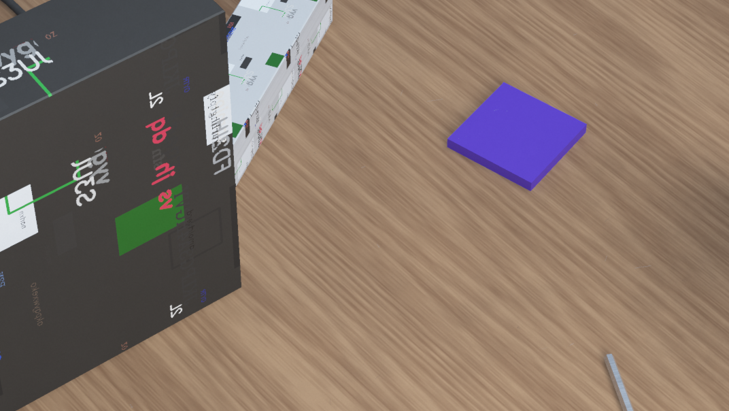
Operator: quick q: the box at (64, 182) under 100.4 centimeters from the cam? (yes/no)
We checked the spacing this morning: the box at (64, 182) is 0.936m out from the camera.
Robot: Yes.
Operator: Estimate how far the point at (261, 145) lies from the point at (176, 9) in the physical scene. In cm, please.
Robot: 21.5 centimeters.
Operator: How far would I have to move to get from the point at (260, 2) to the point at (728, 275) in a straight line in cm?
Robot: 29.5 centimeters.
